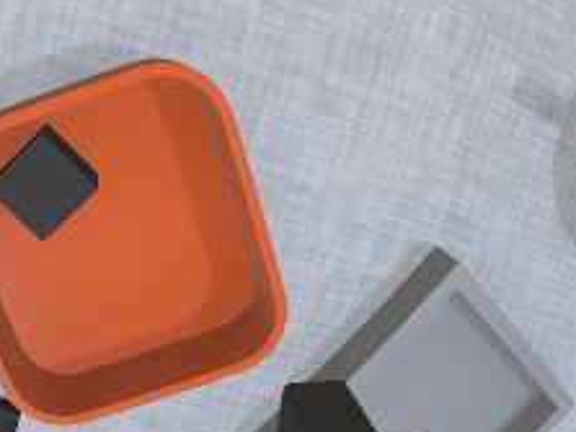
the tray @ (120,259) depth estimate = 21 centimetres
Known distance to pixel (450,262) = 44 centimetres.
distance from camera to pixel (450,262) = 44 centimetres
